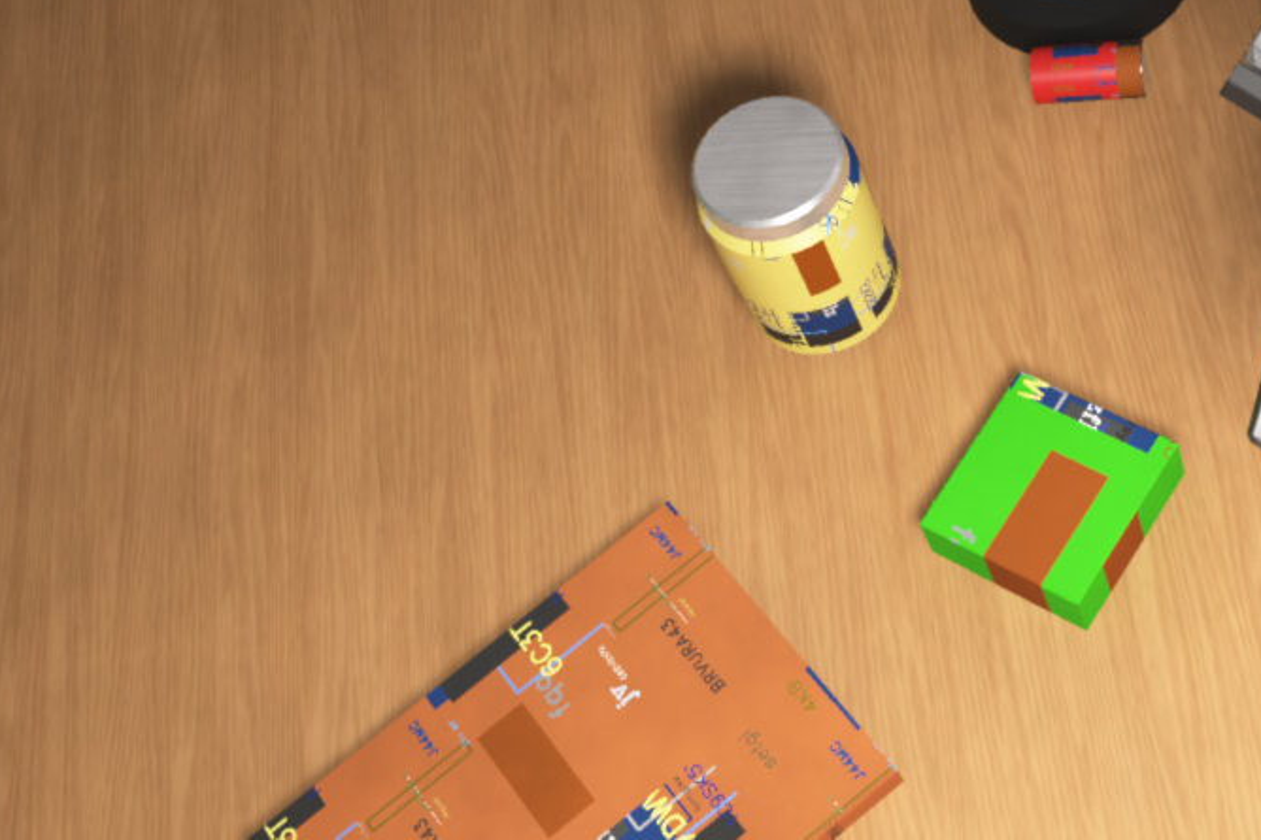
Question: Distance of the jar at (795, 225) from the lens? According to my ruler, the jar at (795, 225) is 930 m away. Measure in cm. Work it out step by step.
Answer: 930 m can't be right, so I'll go by the picture.
True span ≈ 6.7 cm
Edge pixels: (720, 255), (870, 195)
Span in the image = √((870 − 720)² + (255 − 195)²) = 162 px
Focal length ≈ 2250 px
Distance from the camera = focal length × true span / span in the image = 2250 × 6.7 / 162 = 93.1 cm
